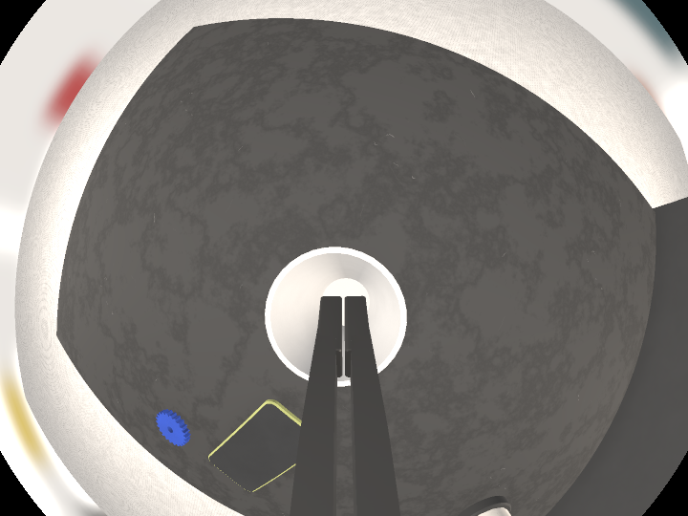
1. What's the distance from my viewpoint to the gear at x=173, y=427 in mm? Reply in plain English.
Depth: 207 millimeters.
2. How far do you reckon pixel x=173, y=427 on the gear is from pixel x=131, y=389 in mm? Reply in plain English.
Straight line: 99 millimeters.
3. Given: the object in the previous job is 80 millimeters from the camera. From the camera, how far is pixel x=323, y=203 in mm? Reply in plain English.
About 233 millimeters from the camera.
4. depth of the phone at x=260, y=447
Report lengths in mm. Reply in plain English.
Around 204 millimeters.
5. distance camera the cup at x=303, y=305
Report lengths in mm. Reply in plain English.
Roughly 169 millimeters from the viewpoint.
